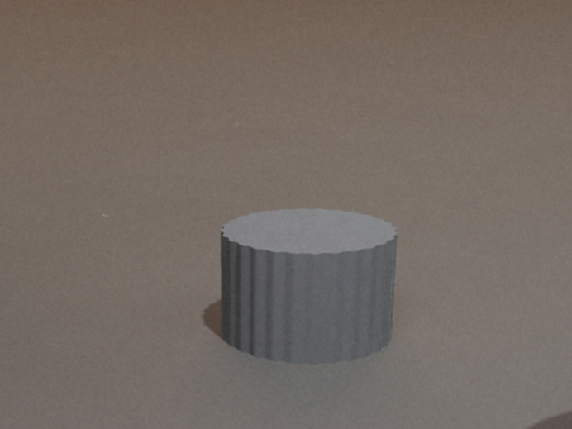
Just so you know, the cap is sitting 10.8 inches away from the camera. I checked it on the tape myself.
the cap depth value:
10.8 inches
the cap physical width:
1.8 inches
